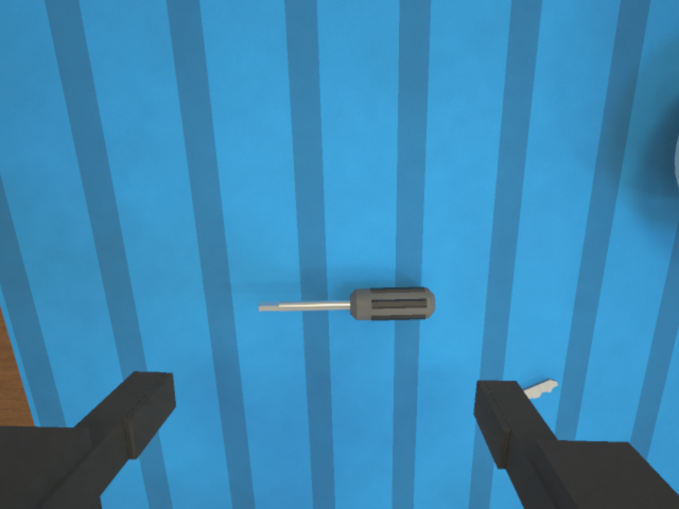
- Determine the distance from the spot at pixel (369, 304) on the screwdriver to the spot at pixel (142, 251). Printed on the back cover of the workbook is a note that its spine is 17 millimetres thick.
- 111 millimetres
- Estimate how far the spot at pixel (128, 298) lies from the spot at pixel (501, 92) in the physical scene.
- 201 millimetres
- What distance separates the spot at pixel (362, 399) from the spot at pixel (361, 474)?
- 52 millimetres
